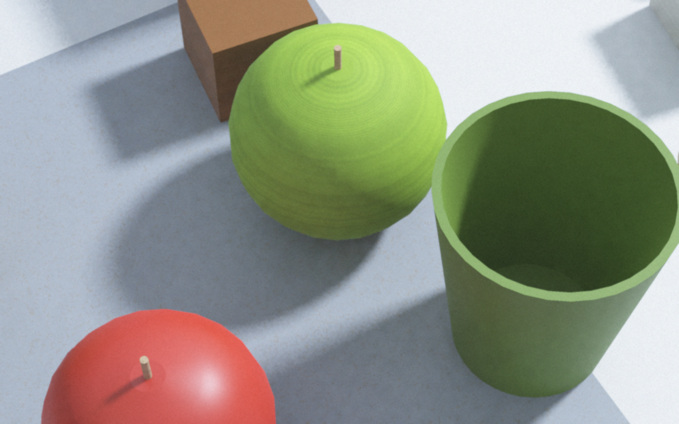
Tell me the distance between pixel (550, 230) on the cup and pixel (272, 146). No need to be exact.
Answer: Roughly 10 cm.
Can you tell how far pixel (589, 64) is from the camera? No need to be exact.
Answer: Roughly 58 cm.
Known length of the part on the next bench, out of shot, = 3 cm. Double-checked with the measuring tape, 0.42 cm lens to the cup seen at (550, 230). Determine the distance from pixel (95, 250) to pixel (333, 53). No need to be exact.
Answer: Roughly 12 cm.
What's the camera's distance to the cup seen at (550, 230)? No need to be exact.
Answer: 0.42 cm can't be right. It looks like about 51 cm.
